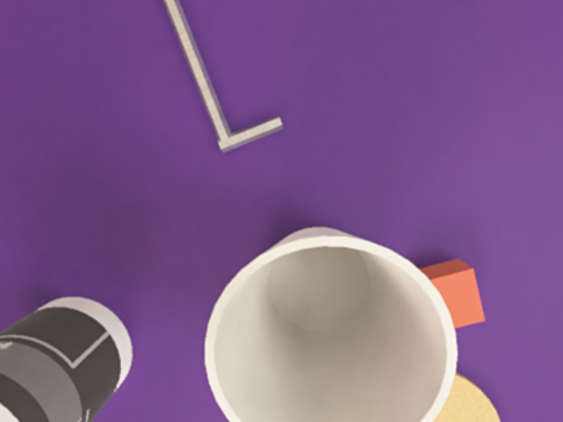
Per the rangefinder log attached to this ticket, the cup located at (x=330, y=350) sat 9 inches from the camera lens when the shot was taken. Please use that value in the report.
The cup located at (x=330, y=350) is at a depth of 9 inches.
